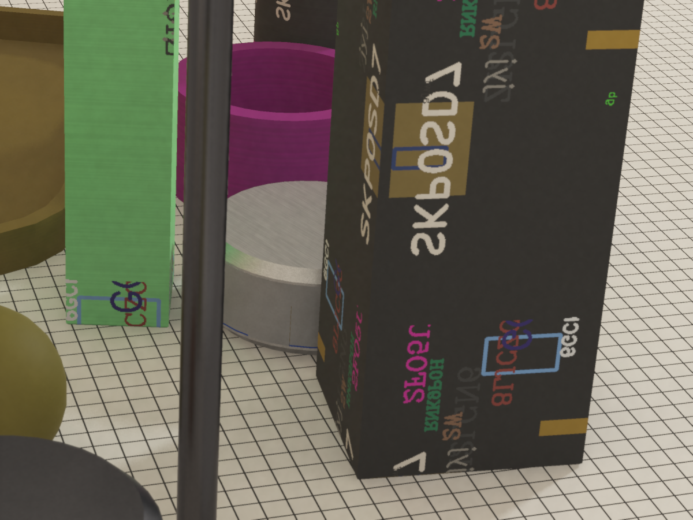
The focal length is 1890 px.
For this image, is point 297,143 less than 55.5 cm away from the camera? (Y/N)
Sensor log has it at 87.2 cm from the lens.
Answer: N
